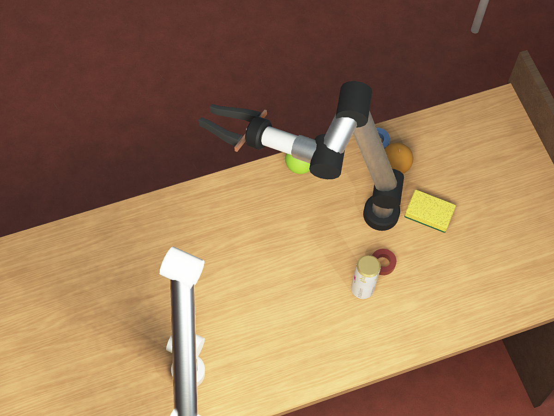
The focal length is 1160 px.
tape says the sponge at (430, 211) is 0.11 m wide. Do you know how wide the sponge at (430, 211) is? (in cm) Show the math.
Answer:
Real span ≈ 11.0 cm (your figure)
So the width is 11.0 cm.
